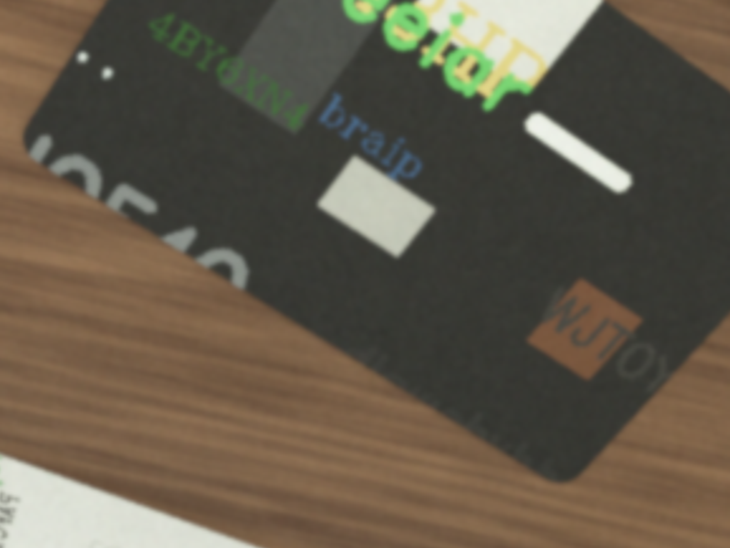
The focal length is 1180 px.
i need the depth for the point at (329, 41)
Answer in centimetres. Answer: around 13.6 cm
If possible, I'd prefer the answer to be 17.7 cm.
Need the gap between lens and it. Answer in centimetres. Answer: around 13.6 cm
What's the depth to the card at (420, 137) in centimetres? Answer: around 14.2 cm
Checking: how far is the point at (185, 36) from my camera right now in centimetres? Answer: around 13.5 cm
